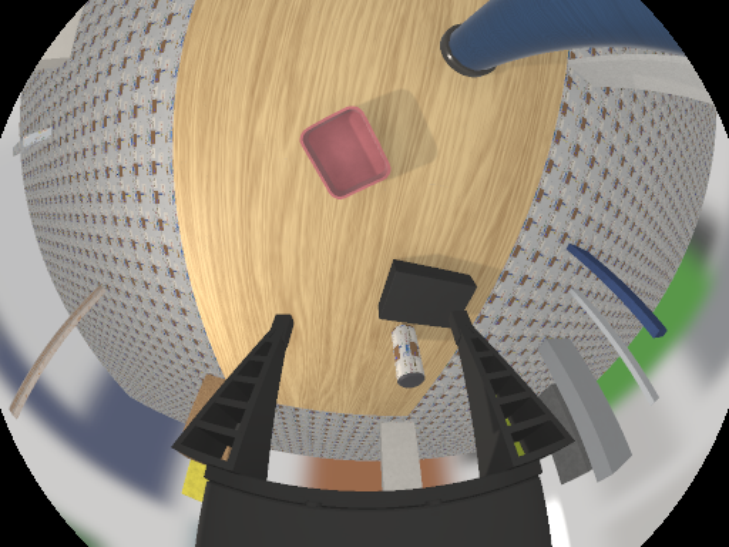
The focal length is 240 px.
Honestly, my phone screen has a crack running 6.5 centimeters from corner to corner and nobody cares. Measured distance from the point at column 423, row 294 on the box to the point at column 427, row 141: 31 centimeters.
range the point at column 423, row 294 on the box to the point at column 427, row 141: 31 centimeters
